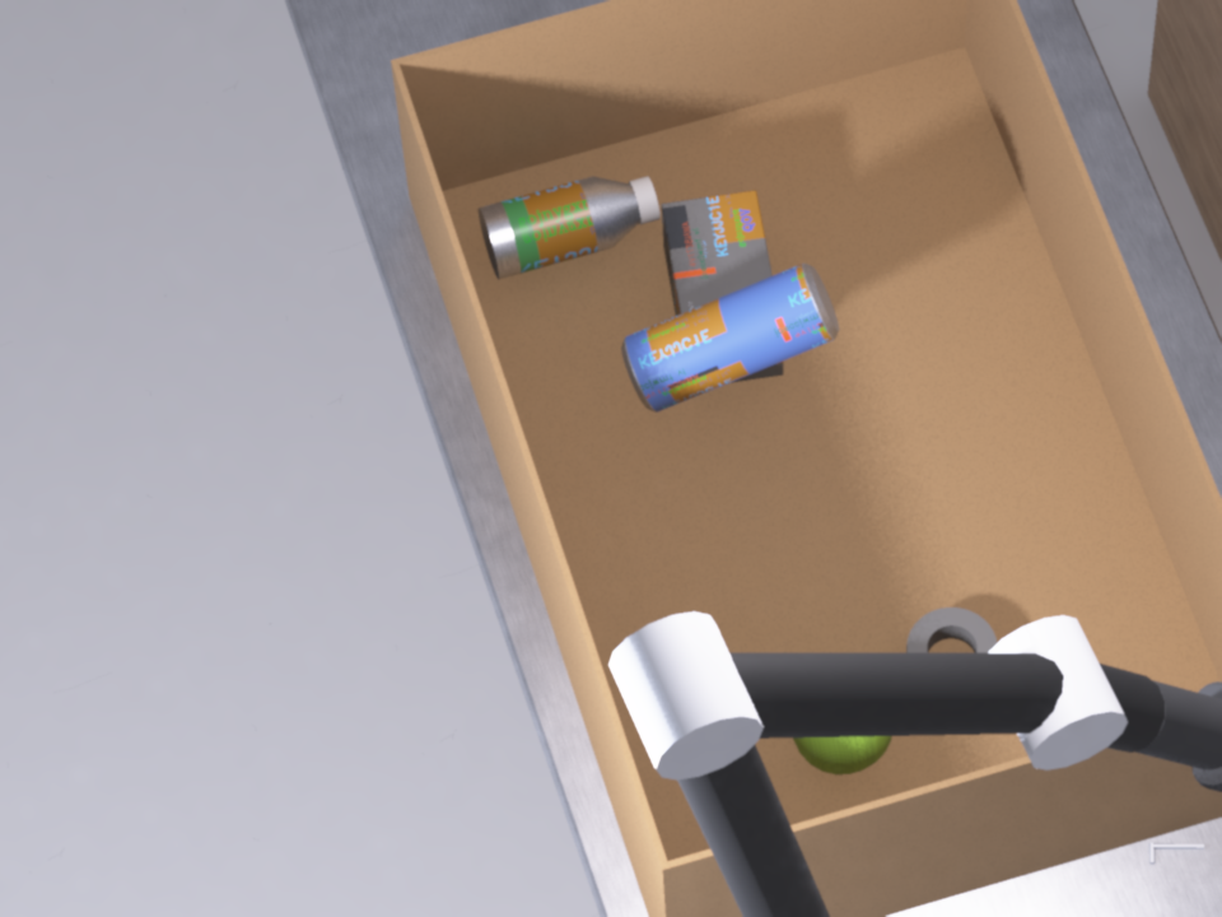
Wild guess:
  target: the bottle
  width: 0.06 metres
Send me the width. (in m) About 0.05 metres.
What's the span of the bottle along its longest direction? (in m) About 0.12 metres.
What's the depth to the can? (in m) About 3.23 metres.
